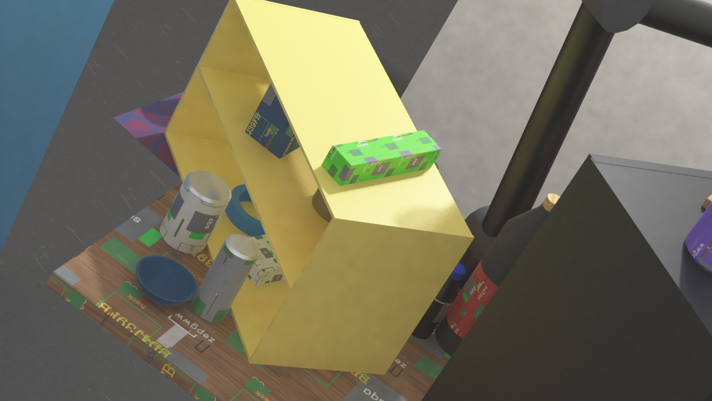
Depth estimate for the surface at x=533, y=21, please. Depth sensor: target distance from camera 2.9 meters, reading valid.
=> 2.9 meters
